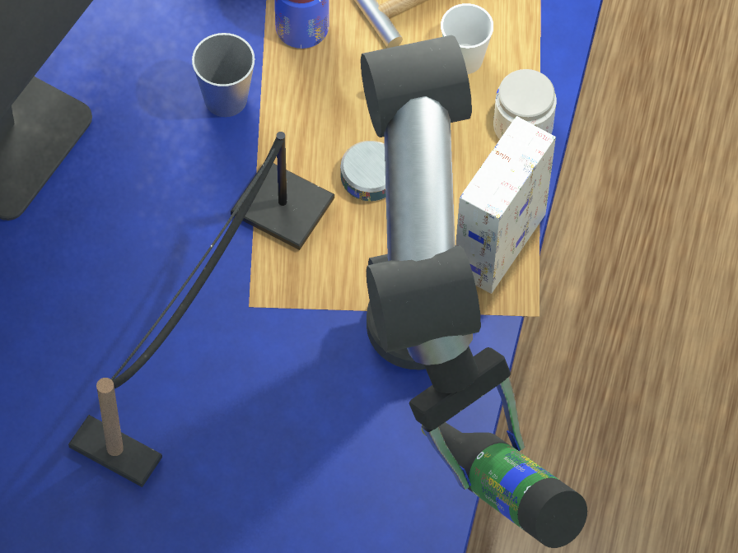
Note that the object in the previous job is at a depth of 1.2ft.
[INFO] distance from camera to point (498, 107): 14ft.
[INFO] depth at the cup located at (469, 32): 14ft.
